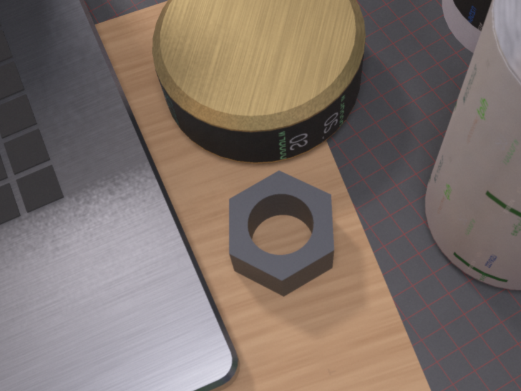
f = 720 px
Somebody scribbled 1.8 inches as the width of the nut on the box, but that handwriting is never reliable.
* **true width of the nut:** 1.5 inches
